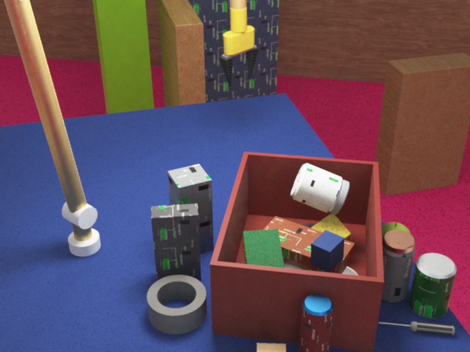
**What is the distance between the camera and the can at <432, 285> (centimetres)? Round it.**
120

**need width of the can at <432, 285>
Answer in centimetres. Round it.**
7

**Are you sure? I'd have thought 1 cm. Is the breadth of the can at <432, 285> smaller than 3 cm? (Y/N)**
N

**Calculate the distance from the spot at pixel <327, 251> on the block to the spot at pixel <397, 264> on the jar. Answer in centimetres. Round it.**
15

